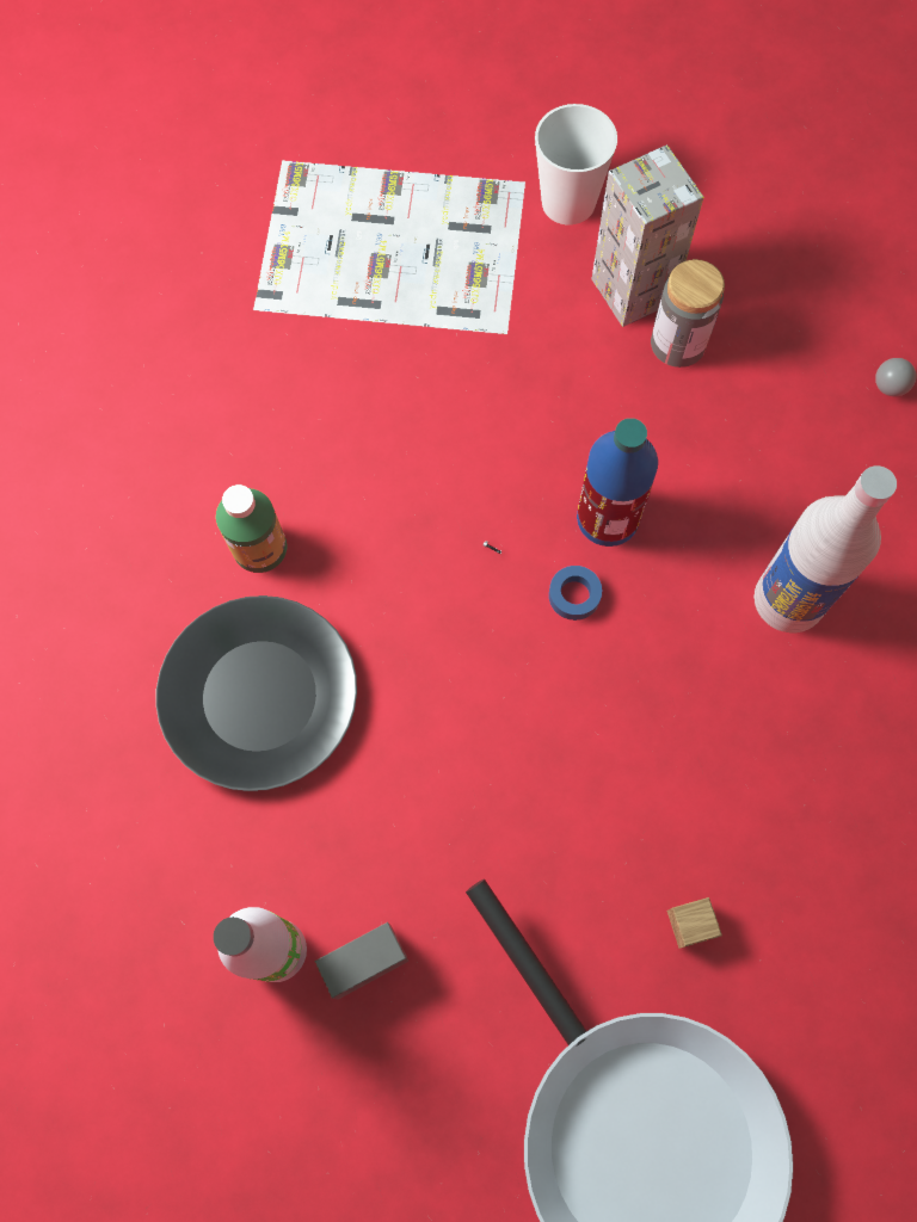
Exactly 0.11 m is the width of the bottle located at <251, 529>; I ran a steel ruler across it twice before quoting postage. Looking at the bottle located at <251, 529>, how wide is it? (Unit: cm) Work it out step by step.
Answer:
True span = 11.0 cm (your figure)
Answer: 11.0 cm
